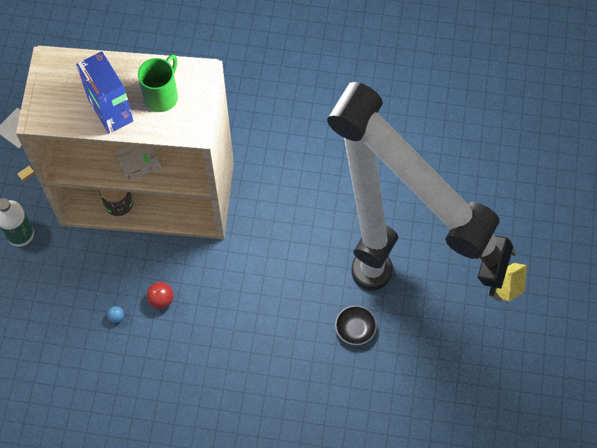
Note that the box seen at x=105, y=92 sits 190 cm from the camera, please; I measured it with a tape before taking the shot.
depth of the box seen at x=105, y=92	190 cm.
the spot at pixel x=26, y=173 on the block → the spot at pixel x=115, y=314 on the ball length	38 cm.
